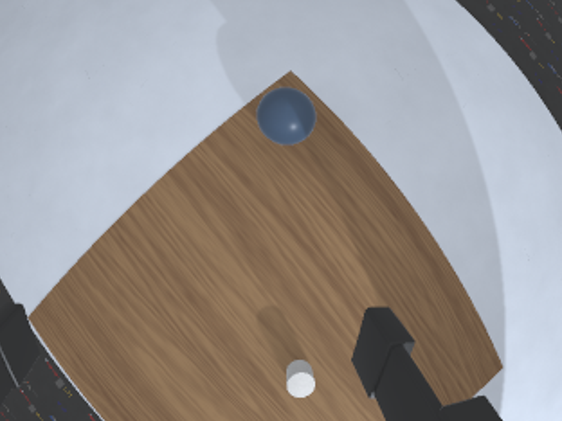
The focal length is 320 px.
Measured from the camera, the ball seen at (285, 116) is 0.206 m away.
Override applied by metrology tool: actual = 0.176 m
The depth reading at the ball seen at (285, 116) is 0.176 m.
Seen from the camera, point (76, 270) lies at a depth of 0.201 m.
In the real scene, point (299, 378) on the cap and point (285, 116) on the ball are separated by 0.155 m, point to point.
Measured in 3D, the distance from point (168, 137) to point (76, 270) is 0.122 m.
